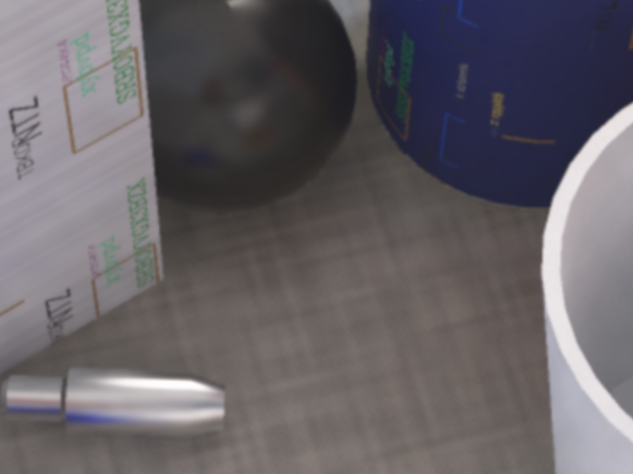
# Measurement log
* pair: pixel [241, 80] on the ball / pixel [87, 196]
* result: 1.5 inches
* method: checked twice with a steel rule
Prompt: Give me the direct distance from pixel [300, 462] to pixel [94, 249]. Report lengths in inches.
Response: 2.3 inches

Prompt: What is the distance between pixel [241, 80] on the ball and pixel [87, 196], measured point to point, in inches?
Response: 1.5 inches

